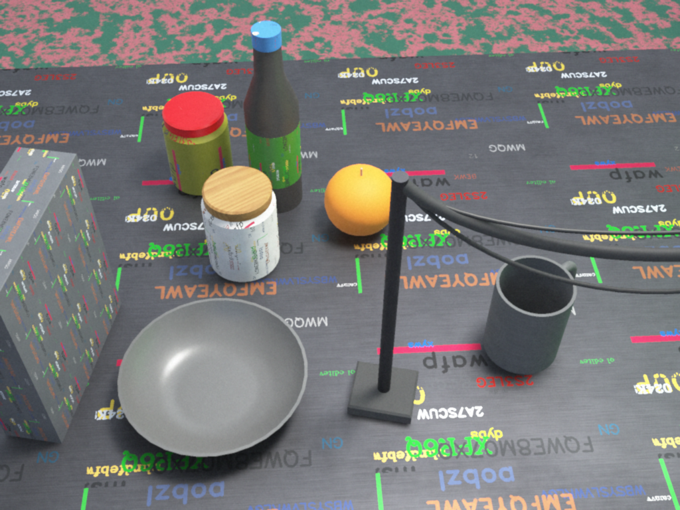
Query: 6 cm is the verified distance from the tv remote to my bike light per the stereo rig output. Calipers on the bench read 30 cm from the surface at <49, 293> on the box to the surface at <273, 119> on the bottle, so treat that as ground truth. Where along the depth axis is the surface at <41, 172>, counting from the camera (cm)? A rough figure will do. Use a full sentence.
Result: The distance between the lens and the surface at <41, 172> is 73 cm.
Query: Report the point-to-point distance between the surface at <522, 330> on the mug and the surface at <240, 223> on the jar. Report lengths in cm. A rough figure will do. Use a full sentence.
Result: Going straight from the surface at <522, 330> on the mug to the surface at <240, 223> on the jar covers 30 cm.
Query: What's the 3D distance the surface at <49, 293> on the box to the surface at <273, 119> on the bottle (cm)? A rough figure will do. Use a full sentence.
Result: The distance from the surface at <49, 293> on the box to the surface at <273, 119> on the bottle is 30 cm.
